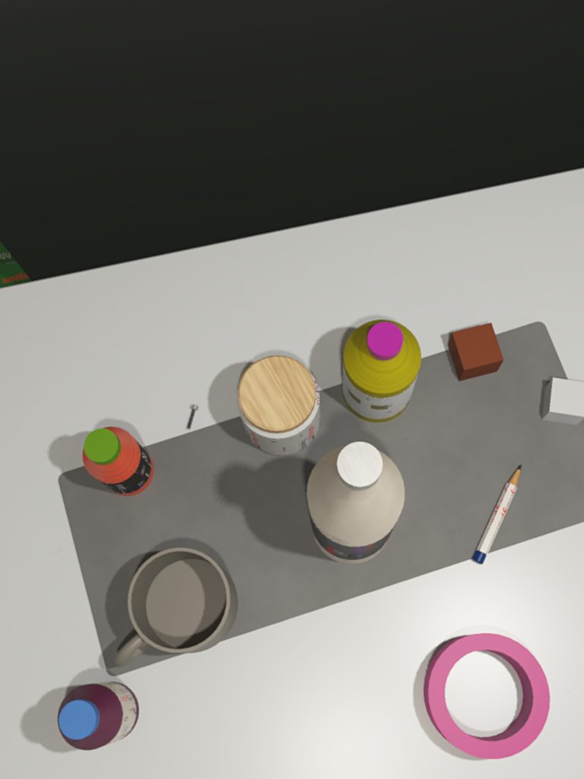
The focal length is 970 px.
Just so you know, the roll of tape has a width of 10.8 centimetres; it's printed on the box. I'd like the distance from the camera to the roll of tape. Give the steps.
Physical size ≈ 10.8 cm, as given
Opposite edges: (423, 696), (549, 696)
Apparent size = 549 - 423 = 126 px
Distance from the camera = focal length · physical size / apparent size = 970 · 10.8 / 126 = 83.1 cm
